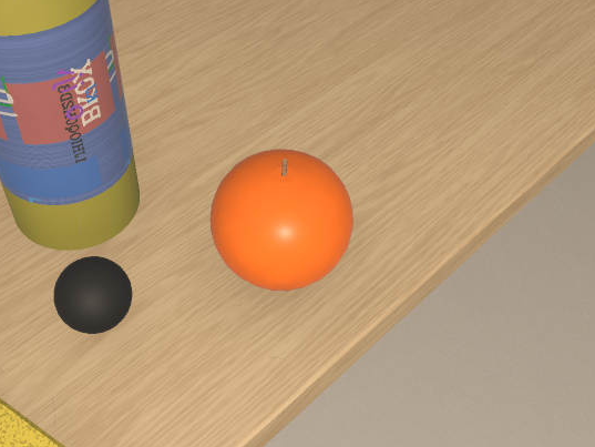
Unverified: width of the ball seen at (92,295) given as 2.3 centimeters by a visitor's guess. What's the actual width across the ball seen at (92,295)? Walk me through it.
Distance ≈ 37.8 cm
Edge pixels: (58, 277), (128, 312)
Apparent size = √((128 − 58)² + (312 − 277)²) = 78 px
Focal length ≈ 750 px
True size = distance × apparent size ÷ focal length = 37.8 × 78 ÷ 750 = 3.9 cm
